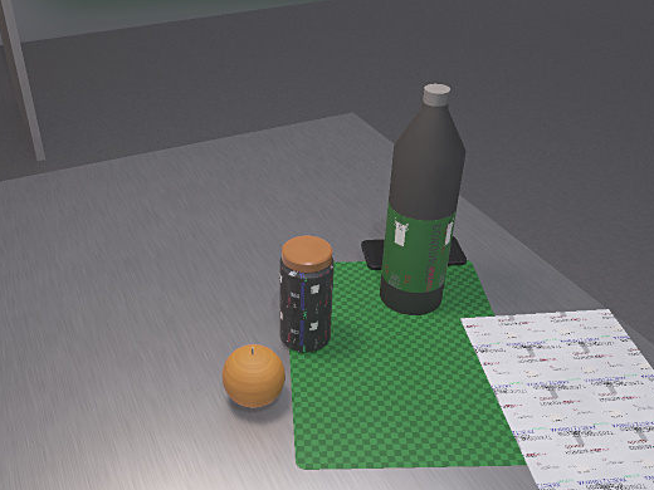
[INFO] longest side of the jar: 15 centimeters
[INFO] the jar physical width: 6.5 centimeters
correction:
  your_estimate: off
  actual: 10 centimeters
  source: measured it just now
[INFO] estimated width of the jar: 10 centimeters
